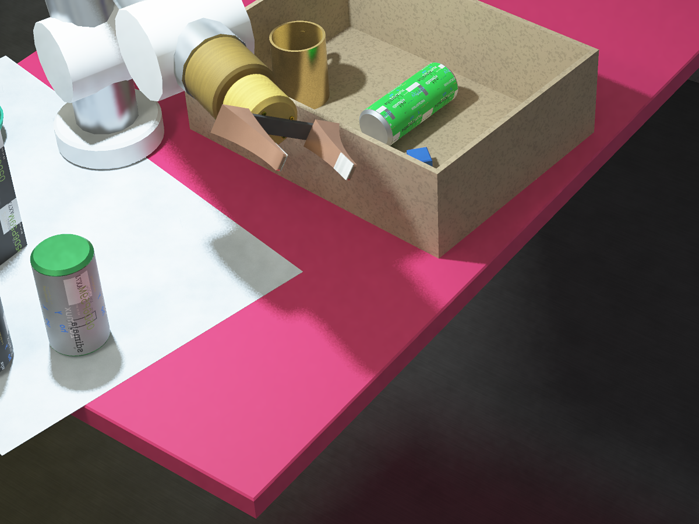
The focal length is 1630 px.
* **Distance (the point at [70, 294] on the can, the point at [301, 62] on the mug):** 0.5 metres.
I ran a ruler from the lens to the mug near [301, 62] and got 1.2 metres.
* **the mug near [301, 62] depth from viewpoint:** 1.2 metres.
